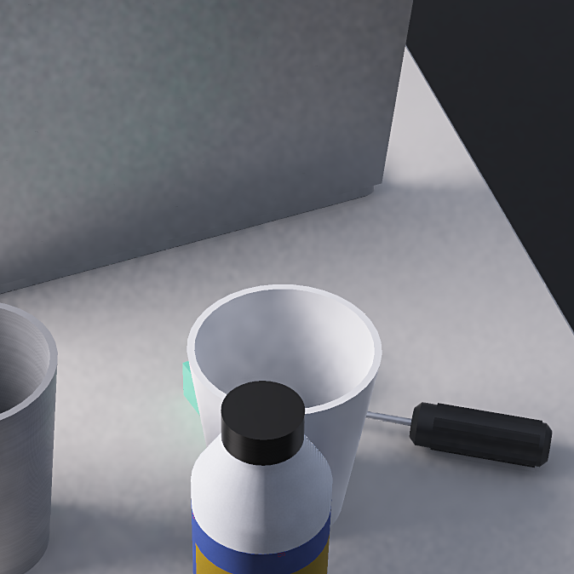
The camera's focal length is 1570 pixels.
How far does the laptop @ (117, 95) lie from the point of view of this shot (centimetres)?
Maybe 72.1 cm.
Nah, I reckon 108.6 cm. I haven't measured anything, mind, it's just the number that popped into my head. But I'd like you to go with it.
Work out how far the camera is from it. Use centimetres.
Somewhere near 72.1 cm.
